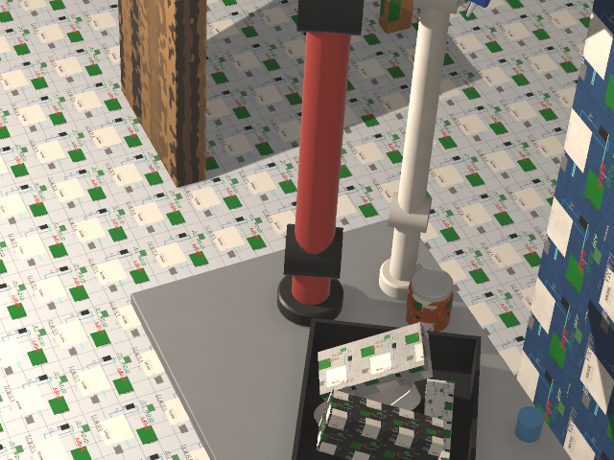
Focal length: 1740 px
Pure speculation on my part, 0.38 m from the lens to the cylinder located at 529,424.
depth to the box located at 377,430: 2.8 m
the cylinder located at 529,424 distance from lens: 2.96 m
